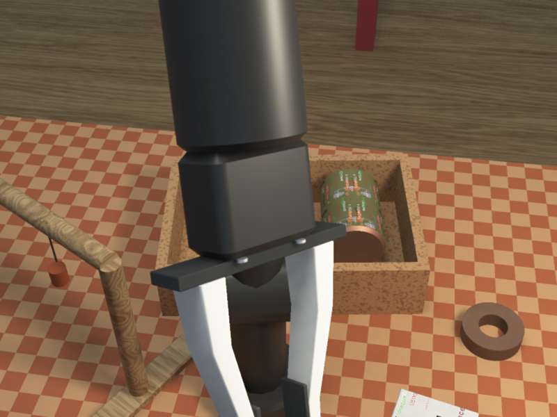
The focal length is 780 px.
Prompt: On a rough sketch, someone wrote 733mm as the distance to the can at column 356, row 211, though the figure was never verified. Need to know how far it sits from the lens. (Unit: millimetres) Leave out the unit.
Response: 915

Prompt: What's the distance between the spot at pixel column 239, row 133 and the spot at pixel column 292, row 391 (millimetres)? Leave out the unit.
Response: 132

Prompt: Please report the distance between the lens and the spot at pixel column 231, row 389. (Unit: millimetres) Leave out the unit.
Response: 327

